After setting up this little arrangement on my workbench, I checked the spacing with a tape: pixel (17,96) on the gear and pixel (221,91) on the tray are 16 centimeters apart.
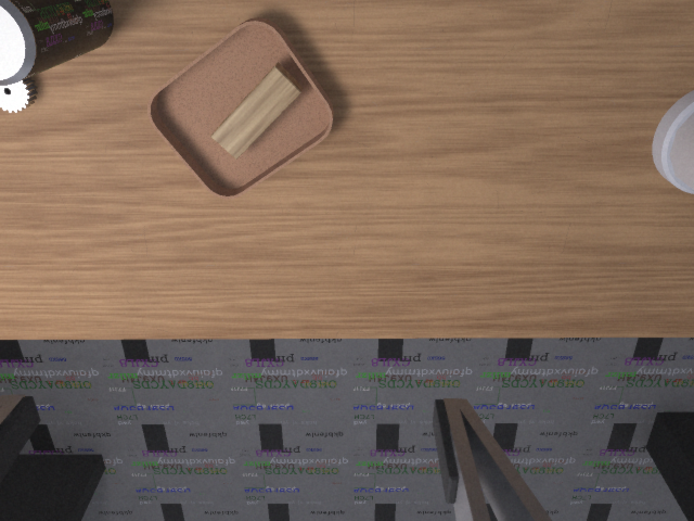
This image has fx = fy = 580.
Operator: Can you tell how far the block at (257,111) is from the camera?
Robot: around 46.1 centimeters
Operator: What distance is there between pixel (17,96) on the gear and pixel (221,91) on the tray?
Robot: 16 centimeters
